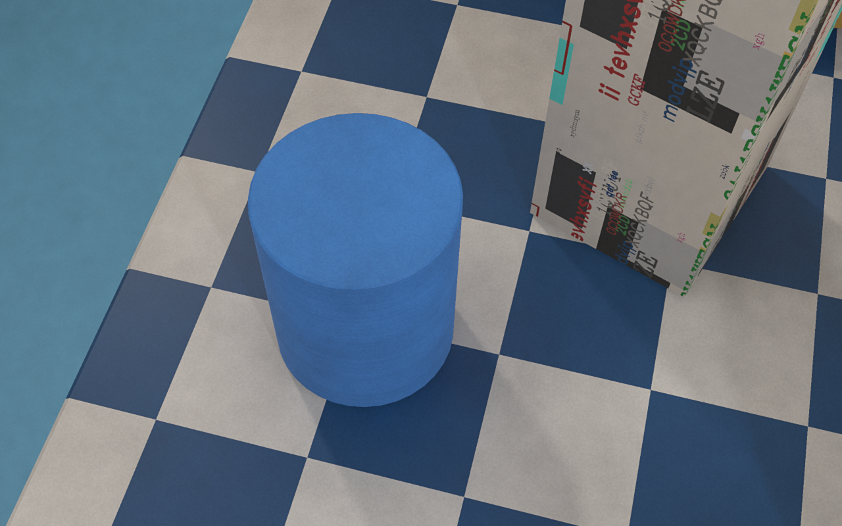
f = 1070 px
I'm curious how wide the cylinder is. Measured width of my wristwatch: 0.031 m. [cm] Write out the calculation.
Depth ≈ 31.2 cm
Endpoints: (257, 253), (457, 266)
Span in pixels = √((457 − 257)² + (266 − 253)²) = 200 px
True span = depth × span in pixels / focal length = 31.2 × 200 / 1070 = 5.8 cm
